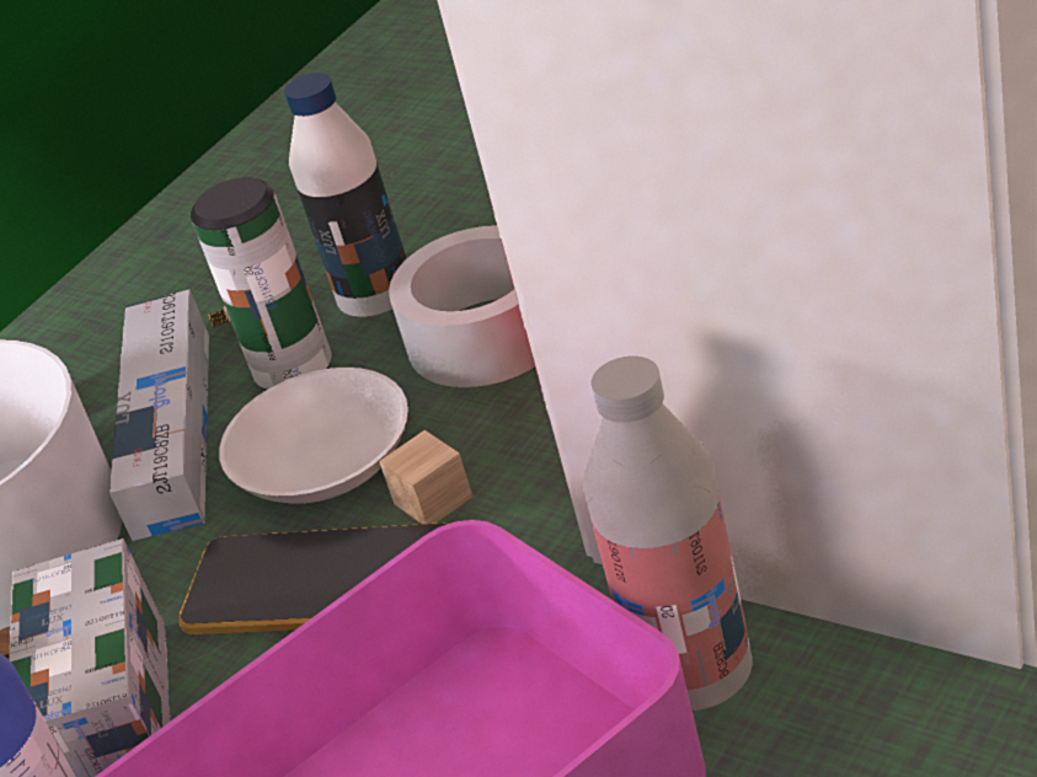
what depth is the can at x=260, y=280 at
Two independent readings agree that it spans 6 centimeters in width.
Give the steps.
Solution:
True size ≈ 6.0 cm (given)
Edges: (220, 294), (299, 266)
Size in pixels = sqrt((299 - 220)^2 + (294 - 266)^2) = 84 px
Focal length ≈ 1850 px
Depth = focal length * true size / size in pixels = 1850 * 6.0 / 84 = 132.1 cm
